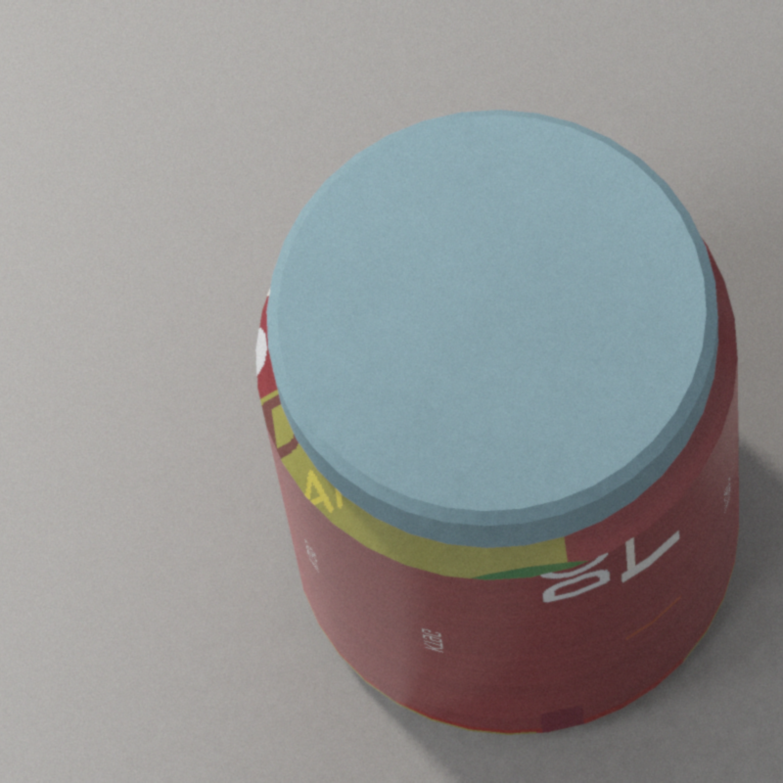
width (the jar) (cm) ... 8.5
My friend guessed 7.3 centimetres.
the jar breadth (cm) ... 8.5
